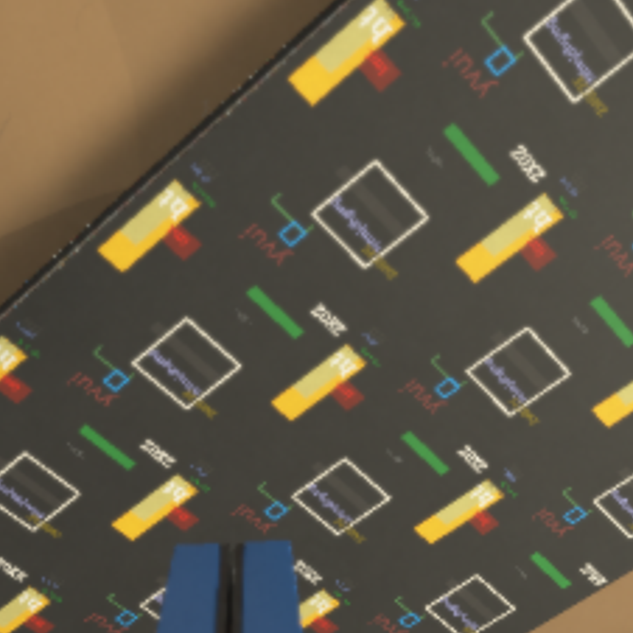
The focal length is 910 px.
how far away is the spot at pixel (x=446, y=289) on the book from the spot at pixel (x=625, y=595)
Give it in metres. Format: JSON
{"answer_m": 0.118}
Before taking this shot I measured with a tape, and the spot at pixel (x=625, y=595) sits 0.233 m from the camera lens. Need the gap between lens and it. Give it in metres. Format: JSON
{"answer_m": 0.233}
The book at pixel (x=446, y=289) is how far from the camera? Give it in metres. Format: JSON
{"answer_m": 0.172}
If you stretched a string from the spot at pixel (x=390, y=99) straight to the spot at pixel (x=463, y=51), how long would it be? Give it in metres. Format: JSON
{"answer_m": 0.014}
